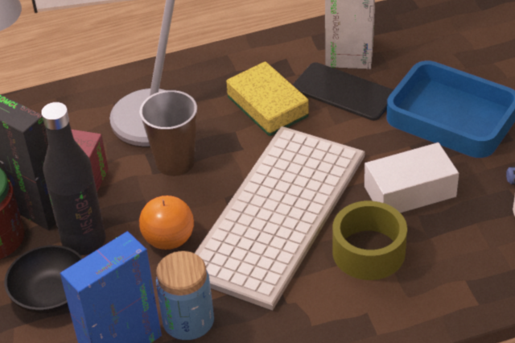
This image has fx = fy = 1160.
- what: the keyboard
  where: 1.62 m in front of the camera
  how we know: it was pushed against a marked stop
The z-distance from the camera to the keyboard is 1.62 m.
